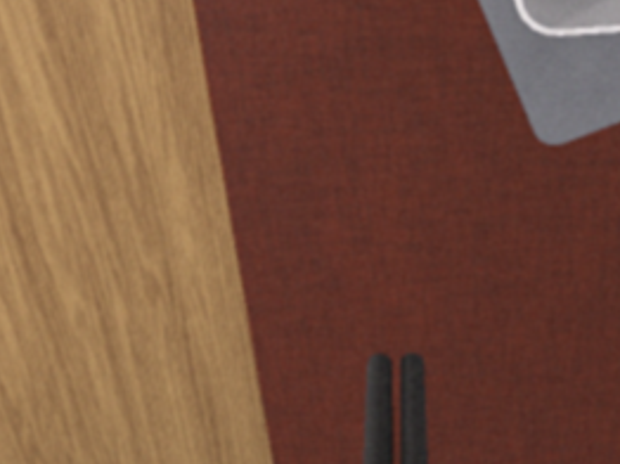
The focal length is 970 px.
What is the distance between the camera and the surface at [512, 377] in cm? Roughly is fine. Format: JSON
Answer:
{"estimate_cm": 54}
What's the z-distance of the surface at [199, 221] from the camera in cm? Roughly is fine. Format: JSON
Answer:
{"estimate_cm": 153}
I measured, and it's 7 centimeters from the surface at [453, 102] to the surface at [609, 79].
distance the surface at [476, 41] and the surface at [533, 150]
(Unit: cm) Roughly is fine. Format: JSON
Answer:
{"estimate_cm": 6}
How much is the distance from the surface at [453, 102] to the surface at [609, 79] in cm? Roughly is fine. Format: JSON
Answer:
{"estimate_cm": 7}
